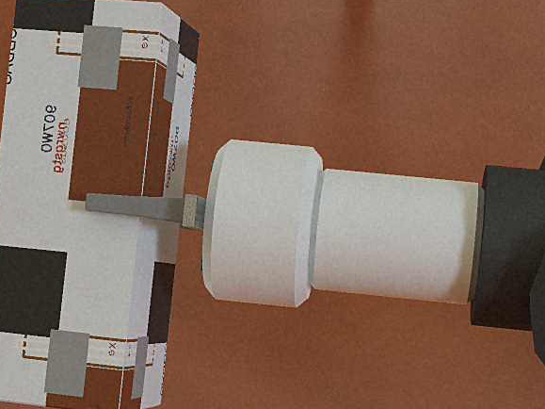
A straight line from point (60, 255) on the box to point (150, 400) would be 86 millimeters long.
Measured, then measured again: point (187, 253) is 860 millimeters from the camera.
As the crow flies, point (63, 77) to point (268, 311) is 255 millimeters.
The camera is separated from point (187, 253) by 860 millimeters.
